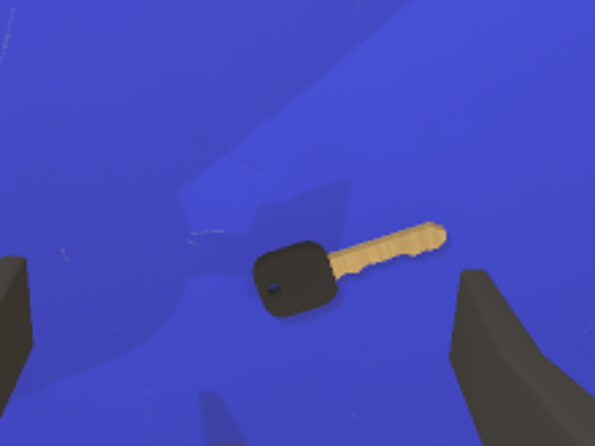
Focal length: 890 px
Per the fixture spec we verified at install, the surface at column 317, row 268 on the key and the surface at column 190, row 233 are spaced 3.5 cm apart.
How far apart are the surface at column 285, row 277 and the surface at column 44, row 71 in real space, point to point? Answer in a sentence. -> Measured in 3D, the distance from the surface at column 285, row 277 to the surface at column 44, row 71 is 8.2 cm.
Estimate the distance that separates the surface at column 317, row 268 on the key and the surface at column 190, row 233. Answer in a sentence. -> The 3D distance between the surface at column 317, row 268 on the key and the surface at column 190, row 233 comes to 3.5 cm.
